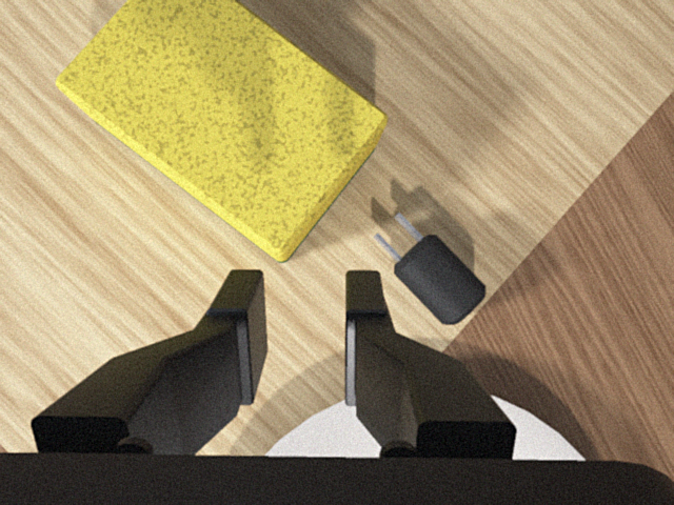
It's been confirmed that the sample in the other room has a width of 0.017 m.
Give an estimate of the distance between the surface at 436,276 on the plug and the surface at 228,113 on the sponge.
0.103 m
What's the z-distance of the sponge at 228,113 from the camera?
0.184 m
